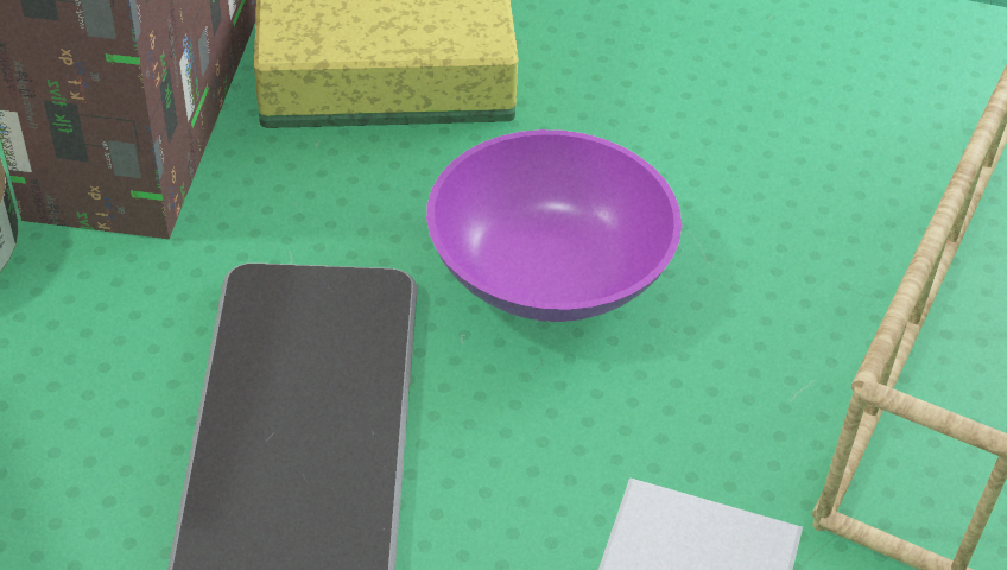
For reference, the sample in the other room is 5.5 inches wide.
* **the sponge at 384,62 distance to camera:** 26.1 inches
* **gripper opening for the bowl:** 3.8 inches
